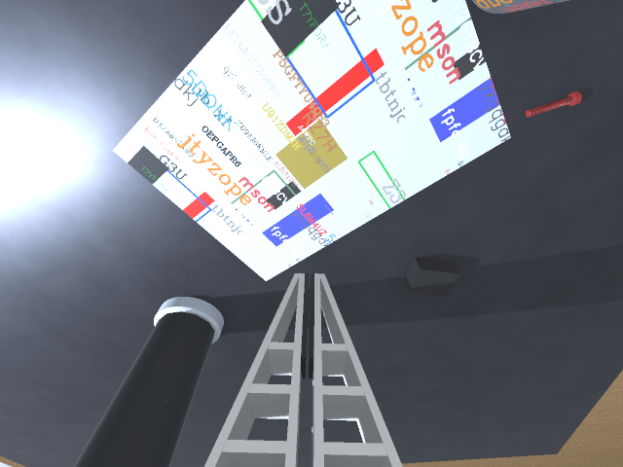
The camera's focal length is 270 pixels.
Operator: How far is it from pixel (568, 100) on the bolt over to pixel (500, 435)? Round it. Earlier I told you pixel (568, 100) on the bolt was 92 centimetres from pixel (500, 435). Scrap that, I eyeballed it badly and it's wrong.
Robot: 73 centimetres
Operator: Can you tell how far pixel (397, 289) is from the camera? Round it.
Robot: 35 centimetres
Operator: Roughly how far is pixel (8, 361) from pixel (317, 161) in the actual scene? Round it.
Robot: 63 centimetres
